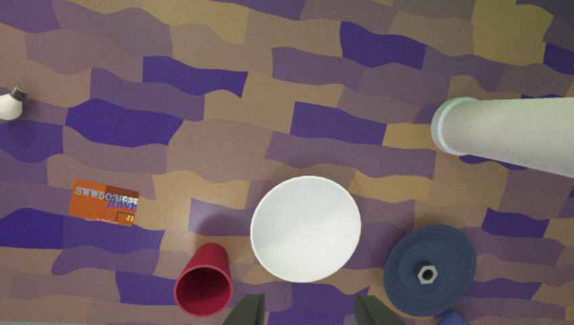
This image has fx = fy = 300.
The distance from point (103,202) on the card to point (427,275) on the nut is 52.6 centimetres.
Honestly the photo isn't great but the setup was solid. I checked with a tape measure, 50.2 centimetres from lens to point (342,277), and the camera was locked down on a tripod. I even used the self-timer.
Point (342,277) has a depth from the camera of 50.2 centimetres.
